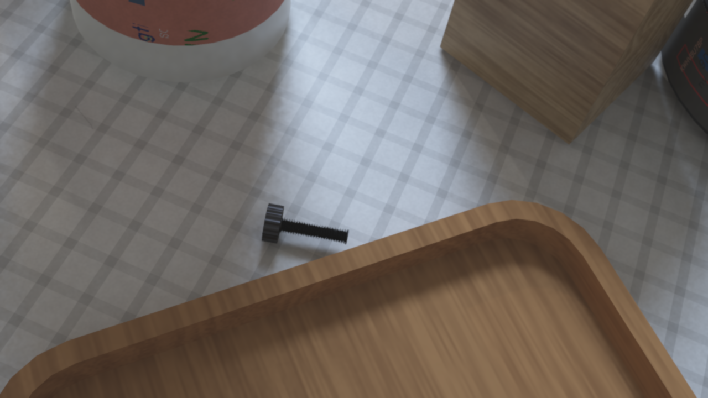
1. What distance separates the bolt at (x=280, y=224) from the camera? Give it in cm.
20.6 cm
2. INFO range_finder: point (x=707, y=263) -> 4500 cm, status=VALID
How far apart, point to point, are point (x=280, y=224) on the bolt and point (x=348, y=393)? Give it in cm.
4.5 cm
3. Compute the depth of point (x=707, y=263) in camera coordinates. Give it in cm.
I think there's been a mix-up: it looks like 22.4 cm, not 4500 cm.
